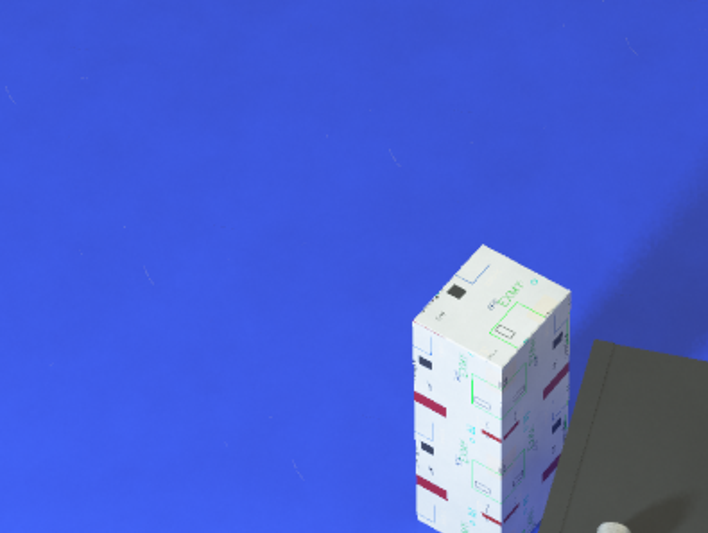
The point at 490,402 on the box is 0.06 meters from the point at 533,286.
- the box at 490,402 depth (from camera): 2.13 meters.
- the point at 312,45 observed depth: 2.46 meters.
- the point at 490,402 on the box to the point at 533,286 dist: 0.06 meters.
